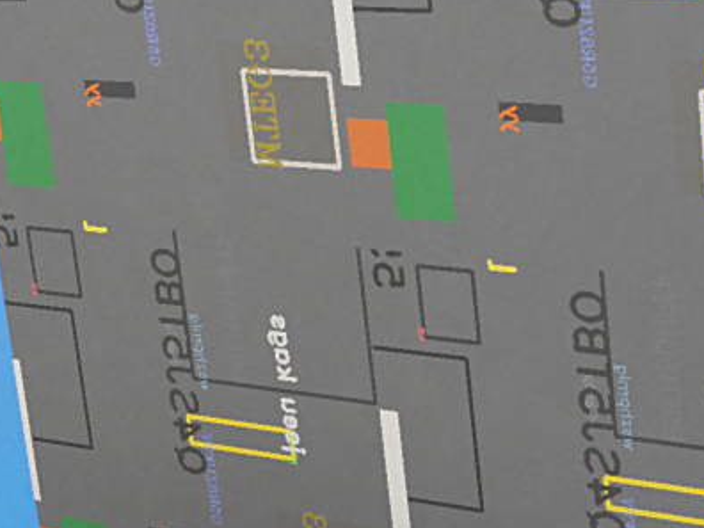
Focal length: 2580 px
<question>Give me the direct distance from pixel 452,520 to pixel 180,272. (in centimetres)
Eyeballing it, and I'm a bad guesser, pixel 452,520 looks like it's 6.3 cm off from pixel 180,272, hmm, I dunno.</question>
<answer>Just about 6.9 cm.</answer>
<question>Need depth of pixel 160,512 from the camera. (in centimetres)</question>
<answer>Looks like 50.3 cm.</answer>
